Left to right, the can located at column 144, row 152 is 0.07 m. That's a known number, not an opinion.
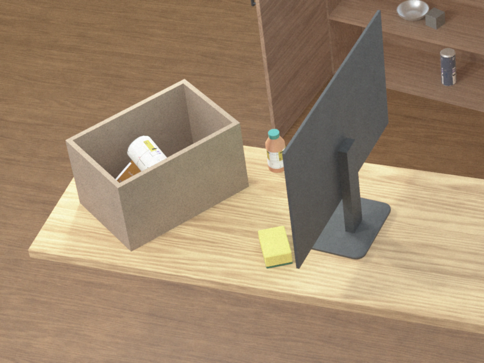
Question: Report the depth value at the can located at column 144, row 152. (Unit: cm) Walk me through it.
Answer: True span ≈ 7.0 cm (given)
Opposite edges: (134, 162), (155, 144)
Apparent span = √((155 - 134)² + (162 - 144)²) = 28 px
Focal length ≈ 1700 px
Distance from the camera = focal length × true span / apparent span = 1700 × 7.0 / 28 = 425.0 cm
